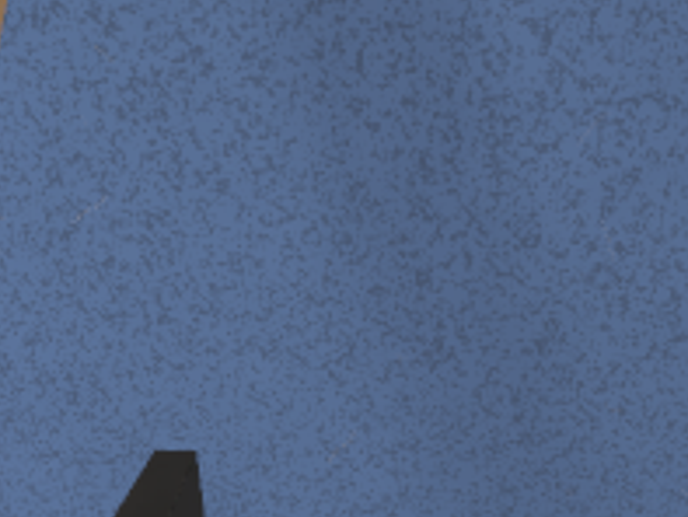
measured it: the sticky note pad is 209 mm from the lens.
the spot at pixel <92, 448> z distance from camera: 435 mm
